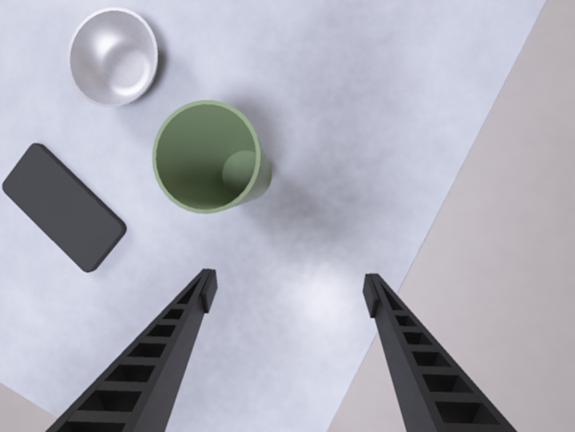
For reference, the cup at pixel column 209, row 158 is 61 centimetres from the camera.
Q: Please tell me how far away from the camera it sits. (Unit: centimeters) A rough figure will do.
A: 61 centimetres
